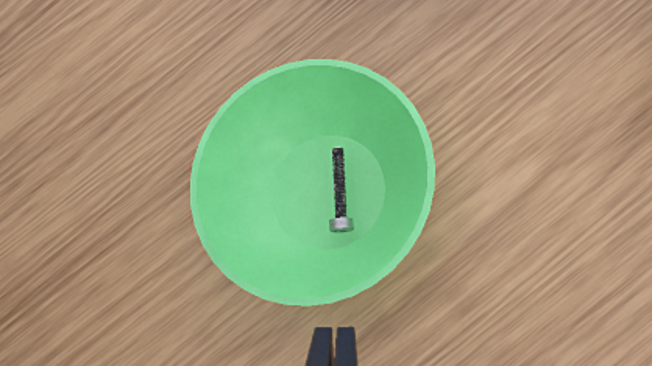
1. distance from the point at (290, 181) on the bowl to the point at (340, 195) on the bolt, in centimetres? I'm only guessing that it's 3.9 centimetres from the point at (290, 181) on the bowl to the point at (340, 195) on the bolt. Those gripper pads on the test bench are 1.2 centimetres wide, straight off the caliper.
3
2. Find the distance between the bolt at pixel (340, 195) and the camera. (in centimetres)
25.3
